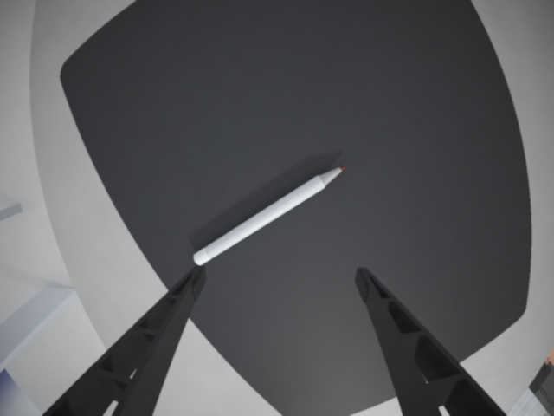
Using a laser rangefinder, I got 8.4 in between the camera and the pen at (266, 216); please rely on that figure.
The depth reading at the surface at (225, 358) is 10.7 in.
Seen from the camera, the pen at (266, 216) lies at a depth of 8.4 in.
